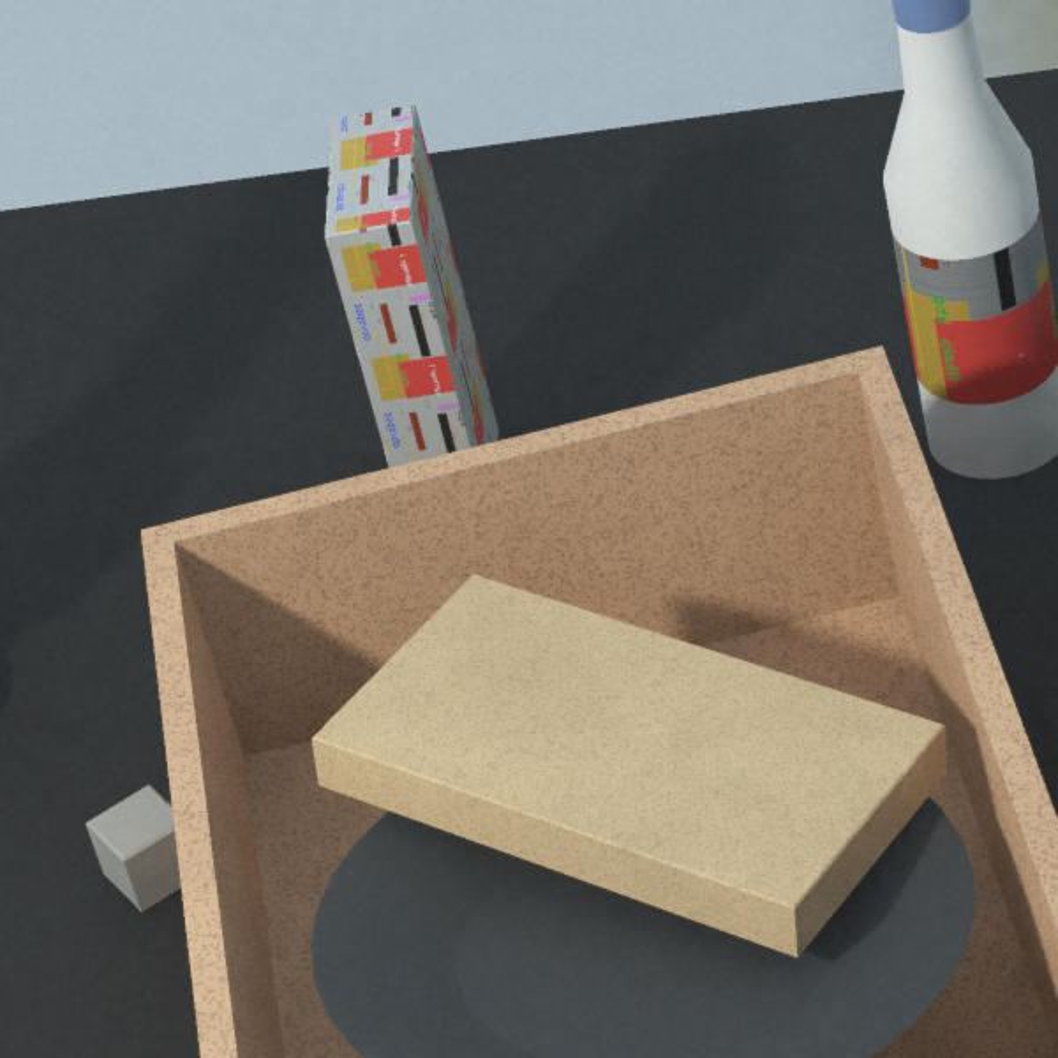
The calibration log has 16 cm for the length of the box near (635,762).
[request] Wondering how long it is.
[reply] 16 cm.
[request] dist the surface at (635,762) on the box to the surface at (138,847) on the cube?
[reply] 19 cm.
